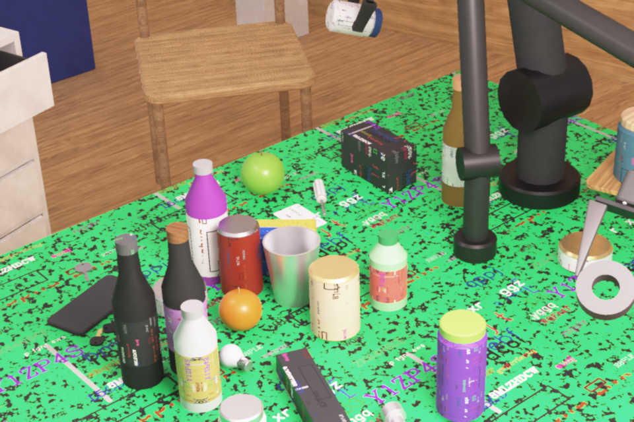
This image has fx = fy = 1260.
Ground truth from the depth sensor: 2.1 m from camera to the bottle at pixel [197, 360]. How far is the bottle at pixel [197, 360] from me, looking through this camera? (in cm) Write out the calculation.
Depth = 210.0 cm (as stated)
There's nothing to calculate: the depth is 210.0 cm.
